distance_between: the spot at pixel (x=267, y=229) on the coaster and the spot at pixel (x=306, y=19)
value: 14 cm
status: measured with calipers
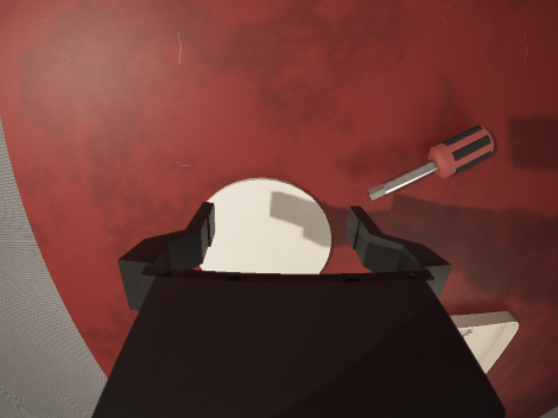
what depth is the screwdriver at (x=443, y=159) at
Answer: The depth is 18.1 cm.
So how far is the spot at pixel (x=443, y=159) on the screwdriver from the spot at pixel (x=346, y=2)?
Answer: 11.6 cm
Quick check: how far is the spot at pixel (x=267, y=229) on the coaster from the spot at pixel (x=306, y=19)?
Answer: You said it's 14 cm.
